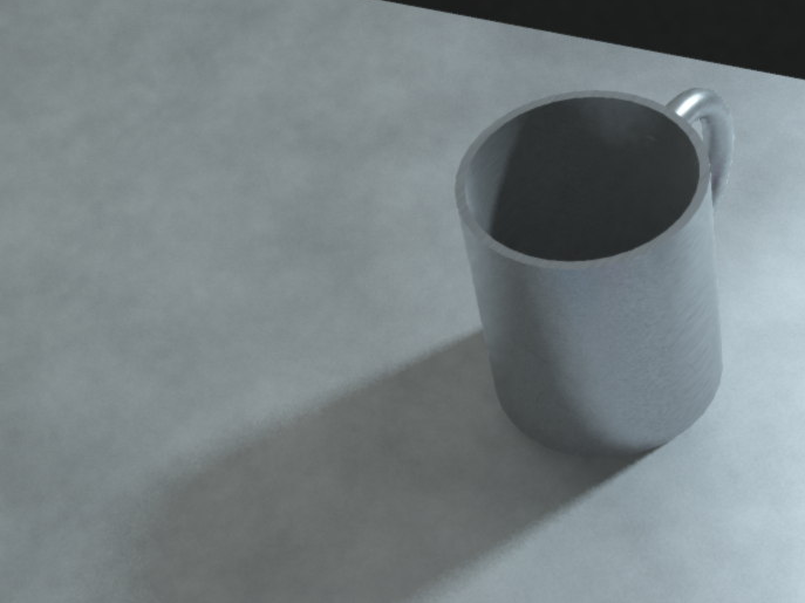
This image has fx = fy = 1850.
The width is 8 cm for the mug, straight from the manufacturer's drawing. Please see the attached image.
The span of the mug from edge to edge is 8 cm.
